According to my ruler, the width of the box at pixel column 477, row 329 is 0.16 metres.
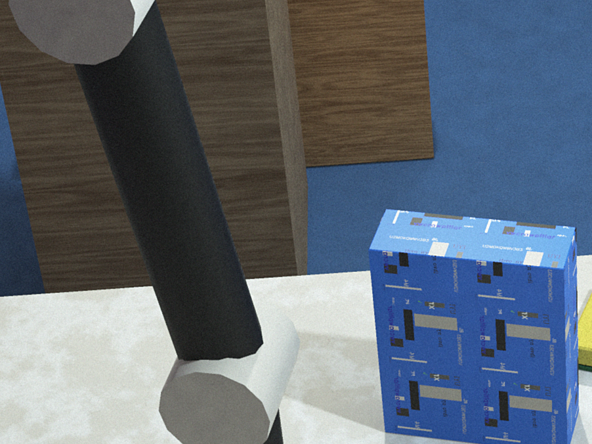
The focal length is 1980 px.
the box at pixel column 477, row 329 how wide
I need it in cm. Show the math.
Real size = 16.0 cm, as given
So the width is 16.0 cm.
